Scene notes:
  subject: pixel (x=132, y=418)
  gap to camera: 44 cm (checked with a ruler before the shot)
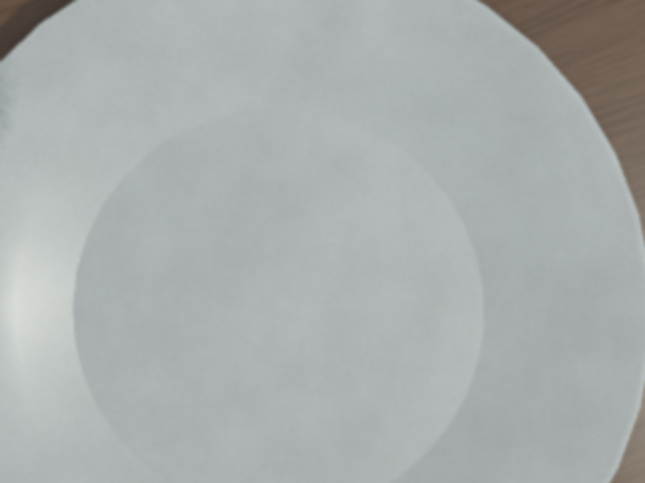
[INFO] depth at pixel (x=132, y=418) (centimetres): 44
